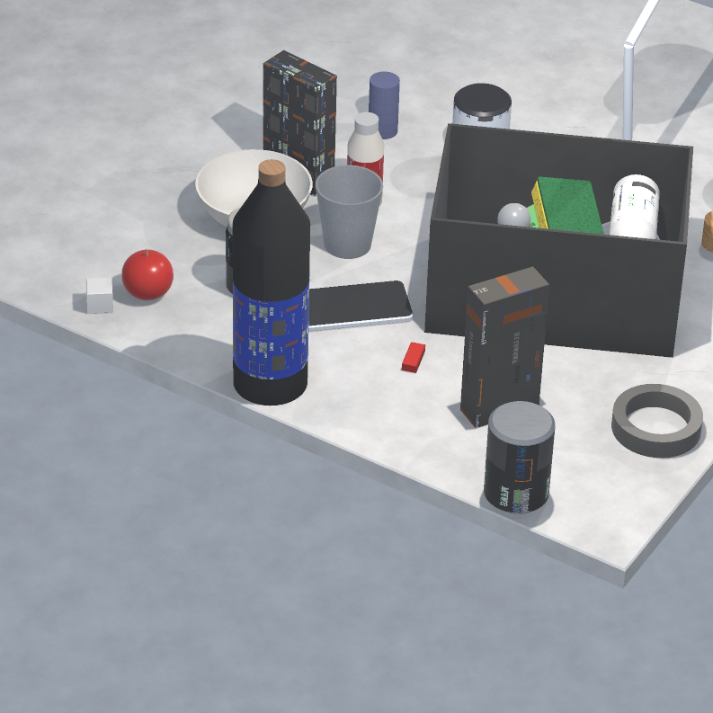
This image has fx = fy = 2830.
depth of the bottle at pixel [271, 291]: 3.21 meters.
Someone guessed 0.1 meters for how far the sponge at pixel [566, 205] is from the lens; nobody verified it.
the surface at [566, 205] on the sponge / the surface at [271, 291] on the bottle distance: 0.41 meters.
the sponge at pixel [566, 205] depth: 3.4 meters.
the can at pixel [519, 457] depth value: 3.12 meters.
